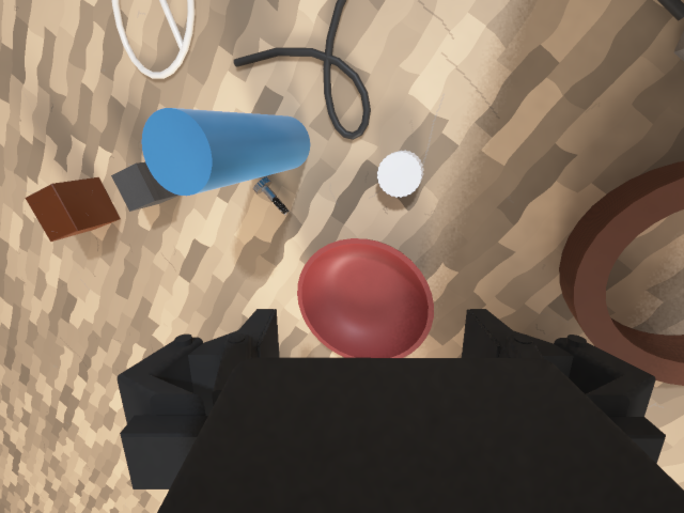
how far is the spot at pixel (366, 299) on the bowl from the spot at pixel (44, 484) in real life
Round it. ~0.62 meters
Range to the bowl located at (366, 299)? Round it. That's 0.21 meters.
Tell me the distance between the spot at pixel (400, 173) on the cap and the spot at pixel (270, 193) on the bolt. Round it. Somewhere around 0.08 meters.
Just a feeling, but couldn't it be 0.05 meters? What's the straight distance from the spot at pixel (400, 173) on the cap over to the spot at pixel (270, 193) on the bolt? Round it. About 0.08 meters apart.
